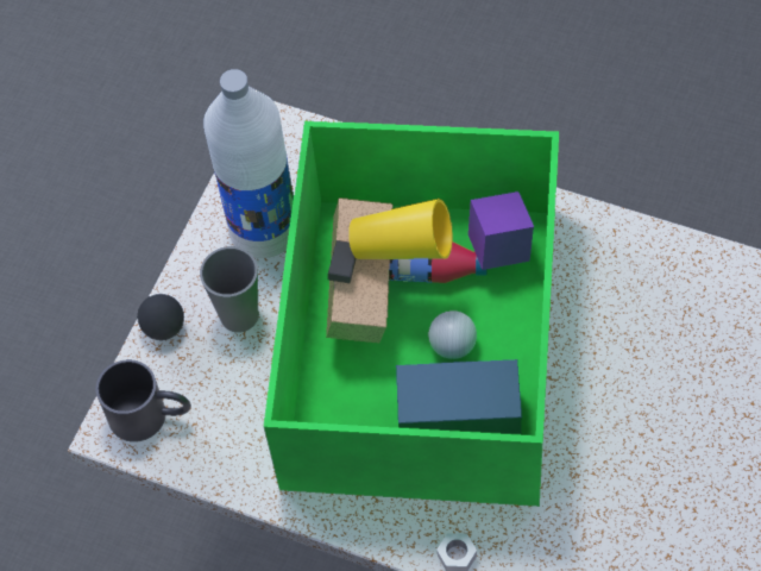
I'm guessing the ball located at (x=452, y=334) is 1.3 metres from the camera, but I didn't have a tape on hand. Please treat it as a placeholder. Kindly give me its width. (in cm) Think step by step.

Distance ≈ 221.2 cm
Opposite edges: (429, 334), (476, 334)
Span in the image = 476 − 429 = 47 px
Focal length ≈ 1890 px
Physical span = distance × span in the image ÷ focal length = 221.2 × 47 ÷ 1890 = 5.5 cm
